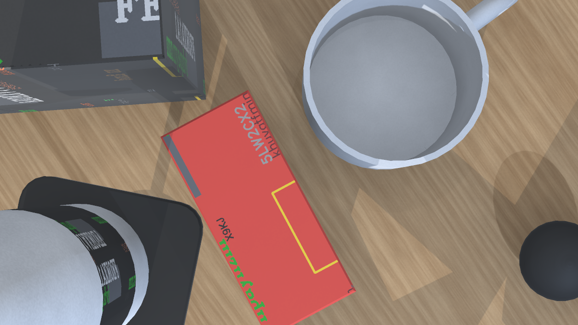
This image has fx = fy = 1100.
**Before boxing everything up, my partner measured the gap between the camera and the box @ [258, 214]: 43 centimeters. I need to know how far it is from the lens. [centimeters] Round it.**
43

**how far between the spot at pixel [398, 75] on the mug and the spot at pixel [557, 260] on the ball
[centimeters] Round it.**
13

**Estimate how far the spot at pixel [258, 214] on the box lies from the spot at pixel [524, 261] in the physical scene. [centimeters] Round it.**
21

